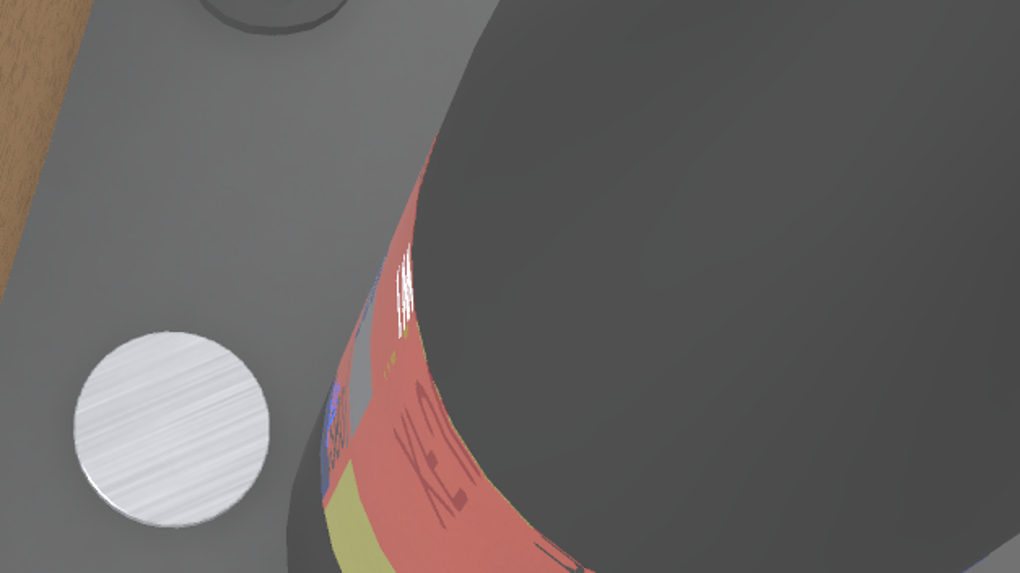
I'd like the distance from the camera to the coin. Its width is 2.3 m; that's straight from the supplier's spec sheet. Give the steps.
2.3 m can't be right, so I'll go by the picture.
Actual size: about 2.3 cm
Edge pixels: (74, 429), (269, 429)
Size in the image = 269 - 74 = 195 px
Focal length: about 3190 px
Depth = focal length * actual size / size in the image = 3190 * 2.3 / 195 = 37.6 cm
